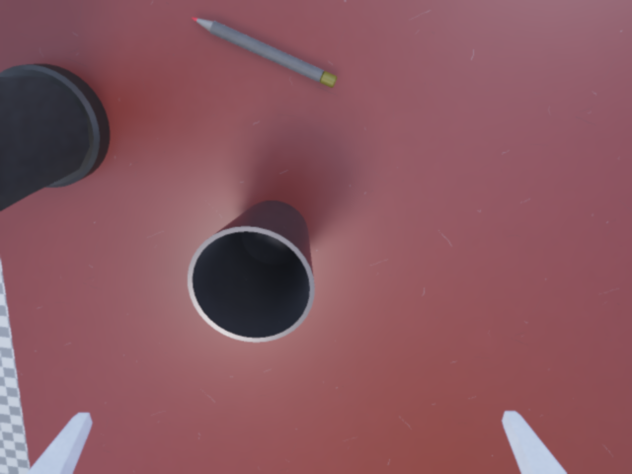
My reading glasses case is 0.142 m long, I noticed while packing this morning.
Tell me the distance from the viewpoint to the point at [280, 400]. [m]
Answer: 0.464
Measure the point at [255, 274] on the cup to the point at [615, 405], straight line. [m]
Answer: 0.335
